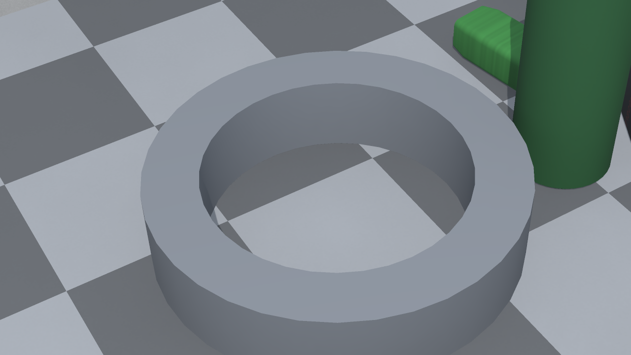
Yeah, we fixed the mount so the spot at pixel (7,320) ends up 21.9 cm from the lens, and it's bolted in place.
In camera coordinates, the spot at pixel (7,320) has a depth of 21.9 cm.
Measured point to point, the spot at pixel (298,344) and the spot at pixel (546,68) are 7.4 cm apart.
